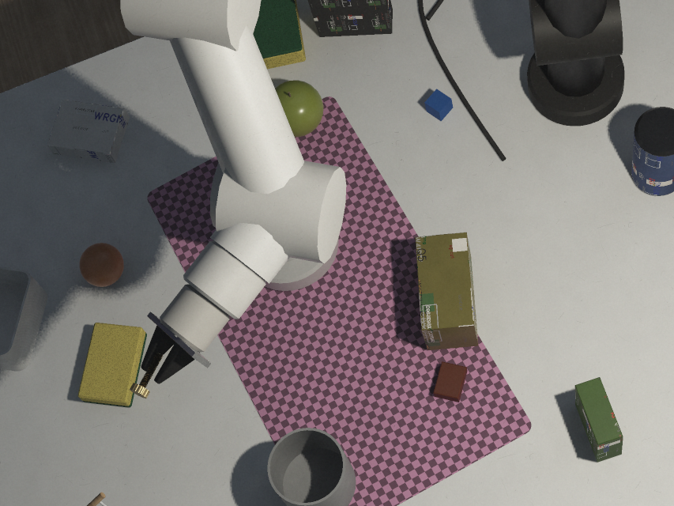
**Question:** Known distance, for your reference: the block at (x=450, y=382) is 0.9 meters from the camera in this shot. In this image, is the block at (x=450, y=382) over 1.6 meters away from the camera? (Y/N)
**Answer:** N

